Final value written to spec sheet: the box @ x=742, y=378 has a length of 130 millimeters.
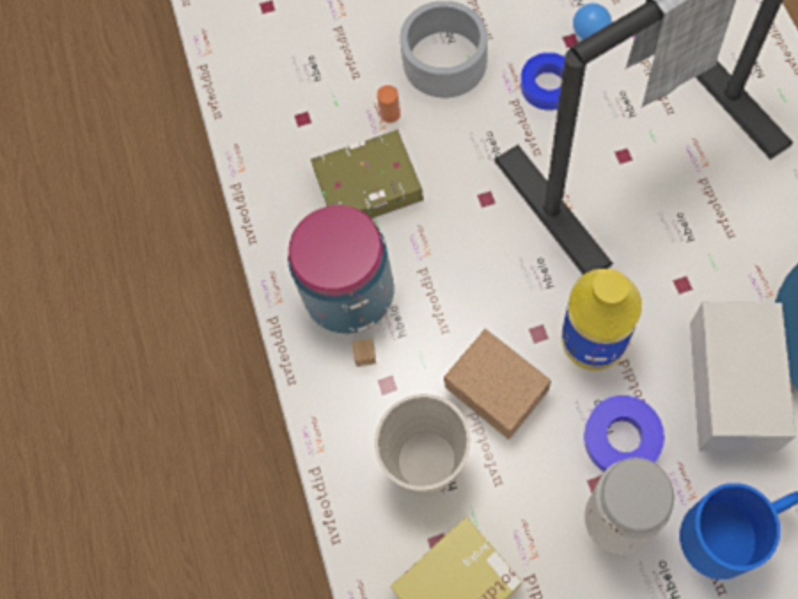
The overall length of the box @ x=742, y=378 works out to 130 millimeters.
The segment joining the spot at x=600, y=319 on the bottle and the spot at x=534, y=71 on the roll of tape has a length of 325 millimeters.
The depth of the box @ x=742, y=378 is 923 millimeters.
